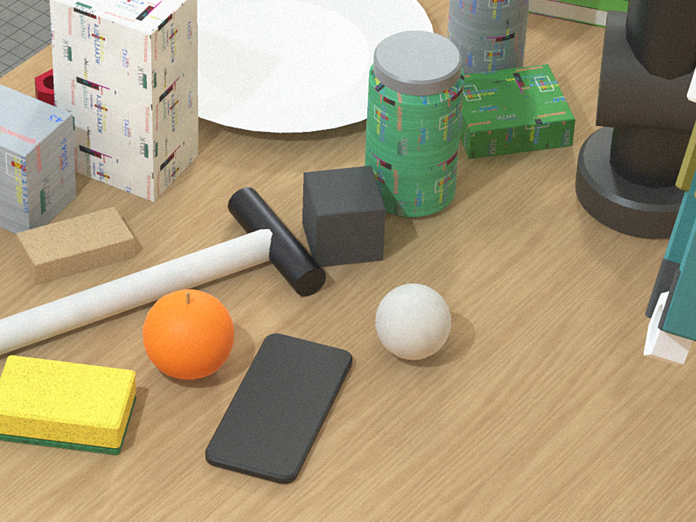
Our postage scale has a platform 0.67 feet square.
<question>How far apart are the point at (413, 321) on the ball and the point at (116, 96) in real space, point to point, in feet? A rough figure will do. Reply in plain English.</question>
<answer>A straight line from the point at (413, 321) on the ball to the point at (116, 96) would be 1 foot long.</answer>
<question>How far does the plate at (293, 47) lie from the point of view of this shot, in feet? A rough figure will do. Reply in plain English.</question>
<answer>Measured from the camera, the plate at (293, 47) is 8 feet away.</answer>
